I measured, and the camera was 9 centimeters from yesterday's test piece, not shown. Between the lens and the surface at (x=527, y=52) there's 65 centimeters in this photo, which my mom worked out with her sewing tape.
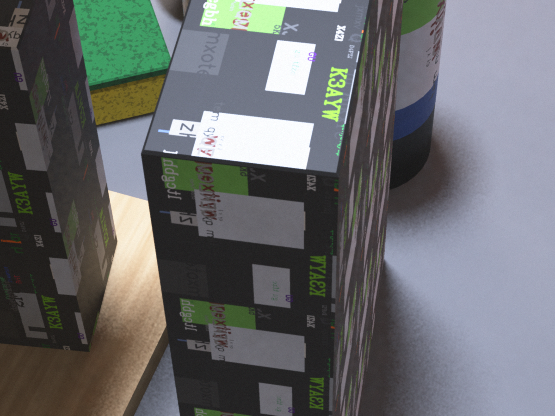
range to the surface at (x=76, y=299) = 50 centimeters
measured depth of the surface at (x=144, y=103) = 62 centimeters
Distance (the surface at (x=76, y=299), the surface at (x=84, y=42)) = 16 centimeters
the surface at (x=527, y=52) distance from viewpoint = 65 centimeters
